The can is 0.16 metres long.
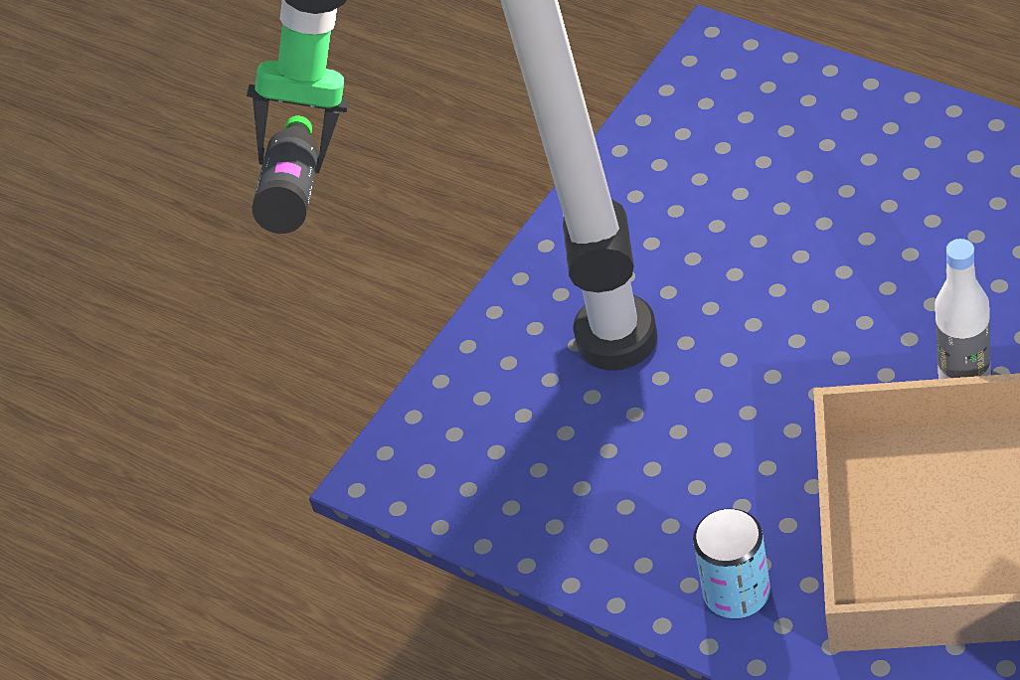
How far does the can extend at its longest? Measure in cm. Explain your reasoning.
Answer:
True size ≈ 16.0 cm (given)
Answer: 16.0 cm
